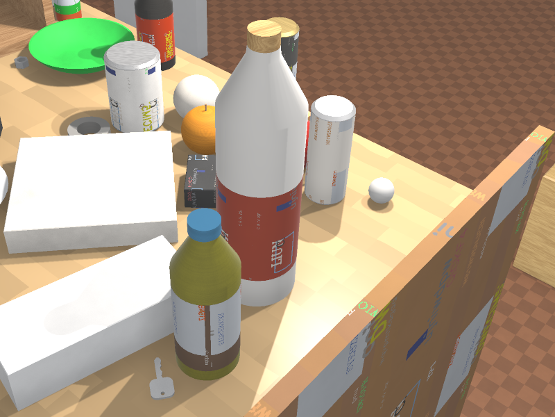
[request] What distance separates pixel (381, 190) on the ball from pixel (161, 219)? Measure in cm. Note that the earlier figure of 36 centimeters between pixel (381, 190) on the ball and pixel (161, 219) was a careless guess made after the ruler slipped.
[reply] 27.4 cm
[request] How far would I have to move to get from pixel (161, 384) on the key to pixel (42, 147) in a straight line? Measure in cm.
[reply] 38.5 cm
